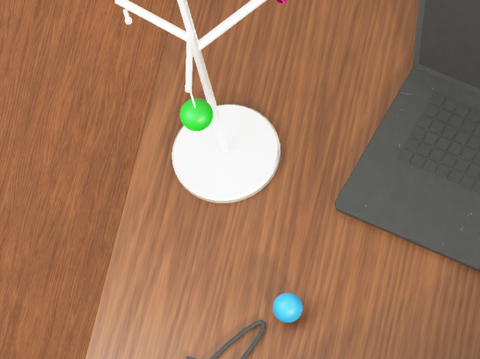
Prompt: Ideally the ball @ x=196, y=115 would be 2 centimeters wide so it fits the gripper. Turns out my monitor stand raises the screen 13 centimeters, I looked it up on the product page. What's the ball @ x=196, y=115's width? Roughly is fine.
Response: About 4 centimeters across.

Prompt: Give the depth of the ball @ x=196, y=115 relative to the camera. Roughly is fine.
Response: I'd estimate 425 centimeters.

